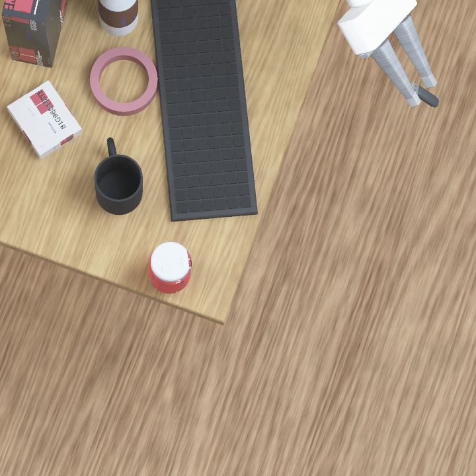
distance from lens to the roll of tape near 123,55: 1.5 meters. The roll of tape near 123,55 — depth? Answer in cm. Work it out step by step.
Depth ~ 150.0 cm, as given
So the depth is 150.0 cm.
